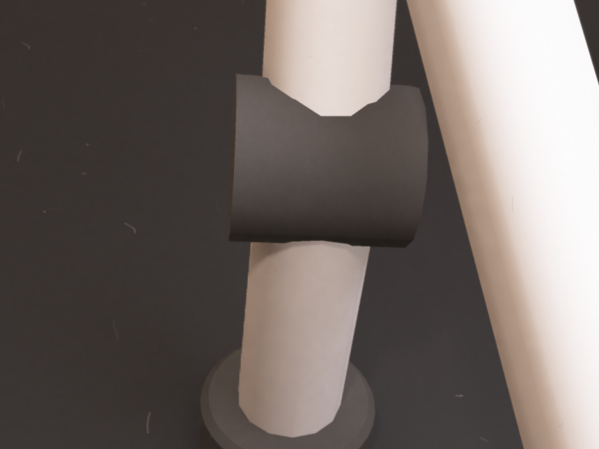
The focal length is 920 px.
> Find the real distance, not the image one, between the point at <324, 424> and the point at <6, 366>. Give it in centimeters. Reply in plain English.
That's roughly 18.7 cm.
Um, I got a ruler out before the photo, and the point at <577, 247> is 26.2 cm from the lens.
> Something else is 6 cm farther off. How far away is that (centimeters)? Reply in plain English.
That comes to 32.2 cm.
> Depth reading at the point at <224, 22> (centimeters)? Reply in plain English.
87.4 cm.
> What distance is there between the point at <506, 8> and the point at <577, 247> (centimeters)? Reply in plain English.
I get 7.6 cm.
